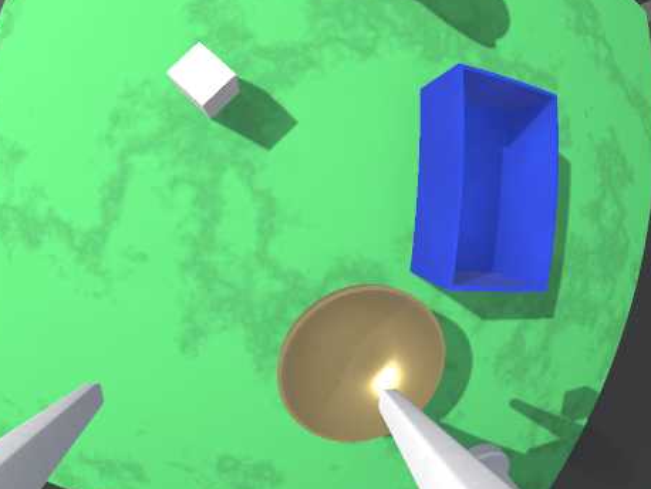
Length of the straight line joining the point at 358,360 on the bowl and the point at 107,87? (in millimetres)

316

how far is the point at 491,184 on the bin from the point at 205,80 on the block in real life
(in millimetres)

252

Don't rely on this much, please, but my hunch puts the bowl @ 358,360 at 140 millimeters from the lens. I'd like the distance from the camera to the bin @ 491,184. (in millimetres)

308

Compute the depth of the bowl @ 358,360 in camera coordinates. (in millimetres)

305

